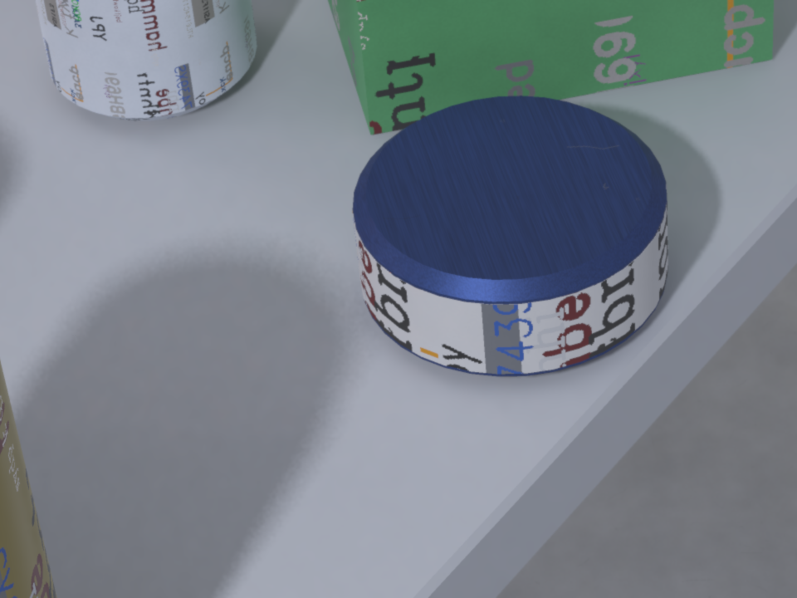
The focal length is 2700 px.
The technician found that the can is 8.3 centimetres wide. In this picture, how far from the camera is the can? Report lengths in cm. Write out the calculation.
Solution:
Physical size ≈ 8.3 cm (as stated)
Edges: (356, 243), (667, 229)
Size in the image = √((667 - 356)² + (243 - 229)²) = 311 px
Distance from the camera = focal length · physical size / size in the image = 2700 · 8.3 / 311 = 72.1 cm
